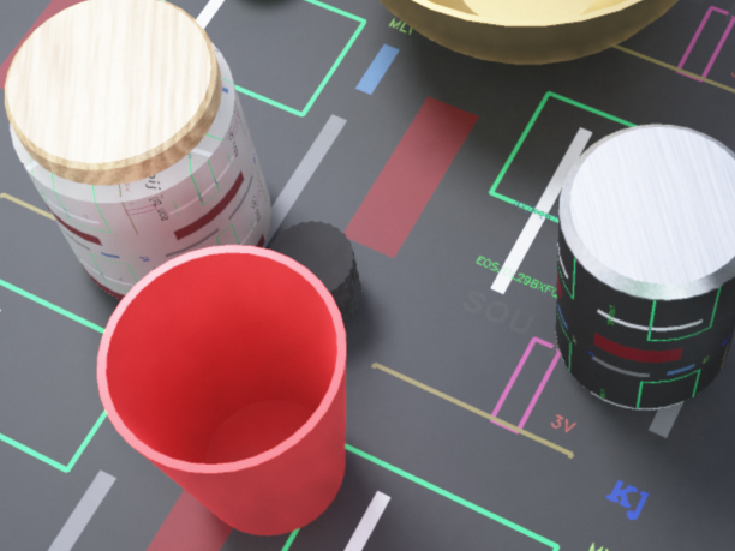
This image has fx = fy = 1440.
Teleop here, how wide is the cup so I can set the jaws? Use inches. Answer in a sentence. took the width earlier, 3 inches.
The cup has a width of 3 inches.
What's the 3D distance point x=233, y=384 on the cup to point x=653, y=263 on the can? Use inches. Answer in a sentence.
Point x=233, y=384 on the cup and point x=653, y=263 on the can are 7 inches apart.
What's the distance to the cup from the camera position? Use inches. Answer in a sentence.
Seen from the camera, the cup lies at a depth of 21 inches.
